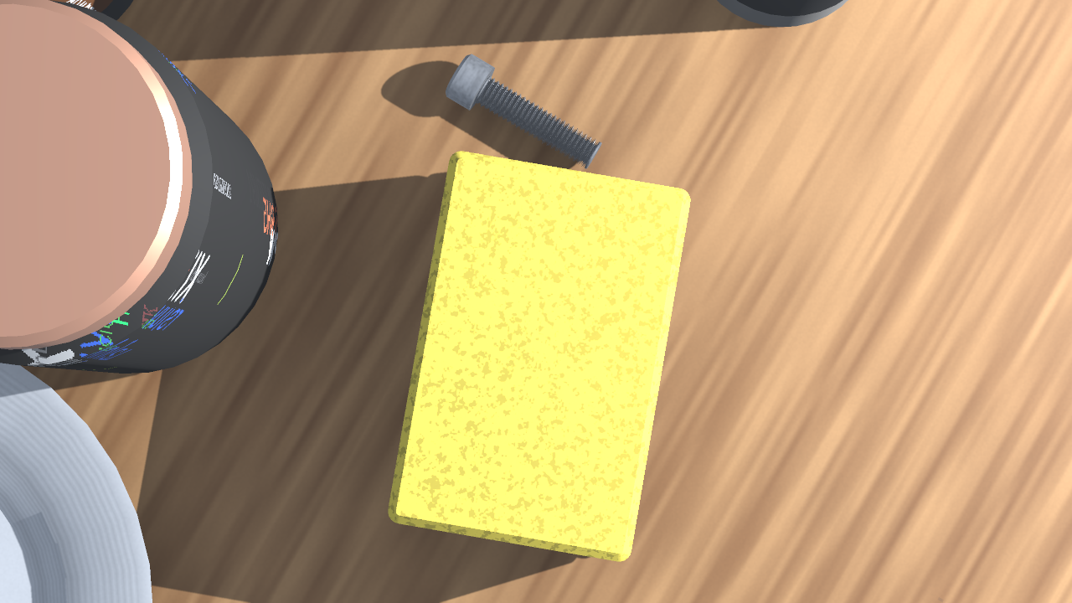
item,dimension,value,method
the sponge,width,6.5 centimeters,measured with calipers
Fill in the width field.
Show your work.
True size = 6.5 cm (as stated)
No estimate is needed, so the answer is 6.5 cm.
